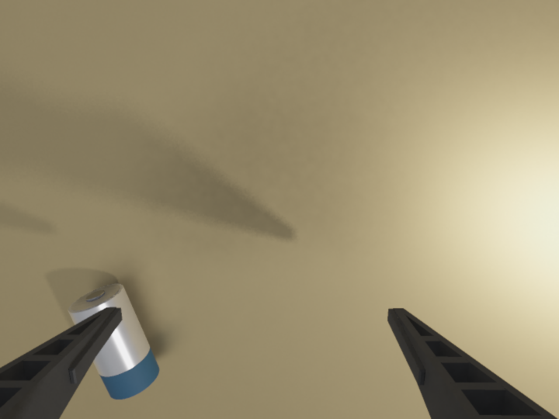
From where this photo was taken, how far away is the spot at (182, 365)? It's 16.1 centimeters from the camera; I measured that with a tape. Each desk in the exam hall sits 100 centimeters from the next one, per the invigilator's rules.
16.1 centimeters
